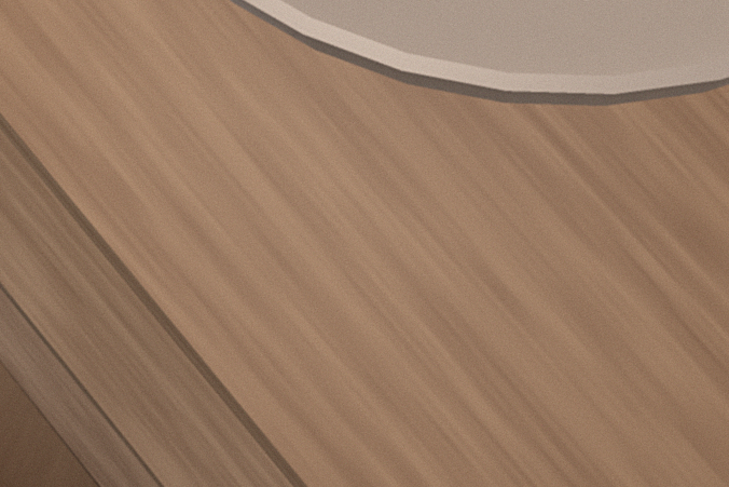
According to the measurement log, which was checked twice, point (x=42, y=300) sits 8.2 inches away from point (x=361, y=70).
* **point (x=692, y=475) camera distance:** 12.5 inches
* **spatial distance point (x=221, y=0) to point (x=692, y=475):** 3.7 inches
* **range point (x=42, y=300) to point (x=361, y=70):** 8.2 inches
